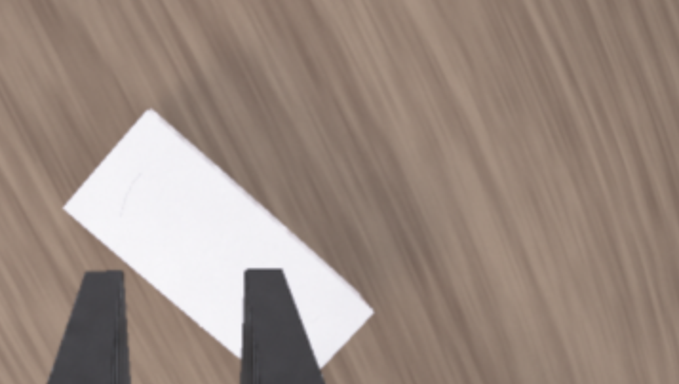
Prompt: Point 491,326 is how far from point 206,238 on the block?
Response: 3.7 in

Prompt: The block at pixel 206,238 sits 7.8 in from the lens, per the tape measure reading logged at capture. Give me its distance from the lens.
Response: 7.8 in

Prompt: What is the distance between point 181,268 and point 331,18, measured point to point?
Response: 3.3 in

